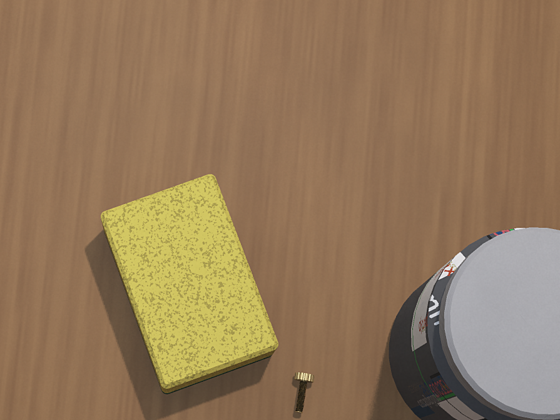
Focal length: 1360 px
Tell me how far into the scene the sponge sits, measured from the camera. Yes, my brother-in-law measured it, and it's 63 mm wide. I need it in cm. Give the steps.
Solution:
True size = 6.3 cm (from the question)
Endpoints: (130, 304), (247, 262)
Size in the image = √((247 - 130)² + (304 - 262)²) = 124 px
Depth = focal length × true size / size in the image = 1360 × 6.3 / 124 = 69.1 cm
